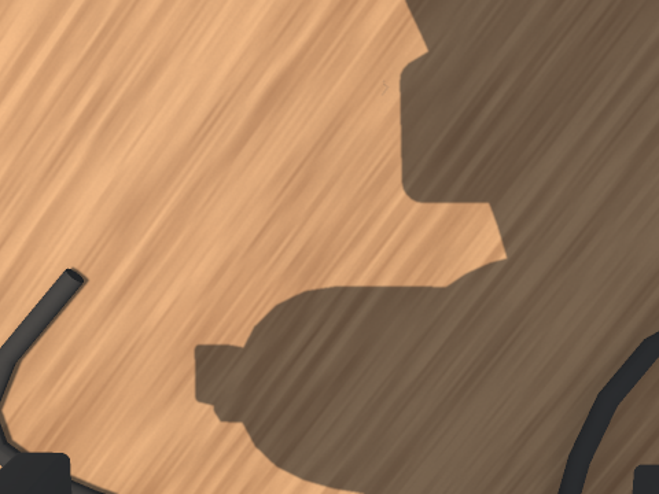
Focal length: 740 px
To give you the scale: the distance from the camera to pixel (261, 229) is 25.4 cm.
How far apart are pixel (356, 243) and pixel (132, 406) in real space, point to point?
It comes to 9.9 cm.
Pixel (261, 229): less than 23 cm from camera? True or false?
False.
